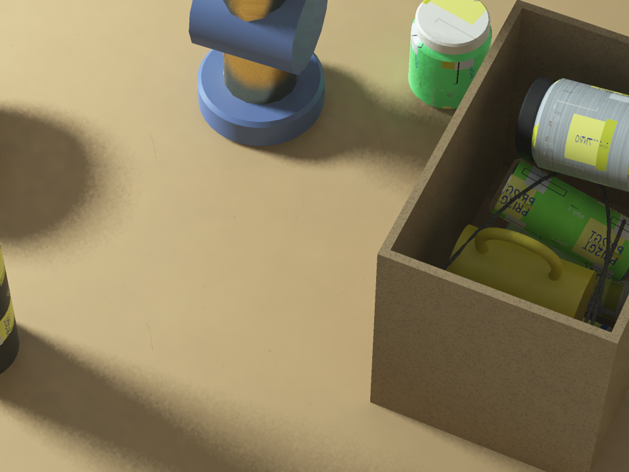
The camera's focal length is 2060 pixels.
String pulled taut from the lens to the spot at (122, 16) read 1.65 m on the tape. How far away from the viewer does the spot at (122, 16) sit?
1.65 m
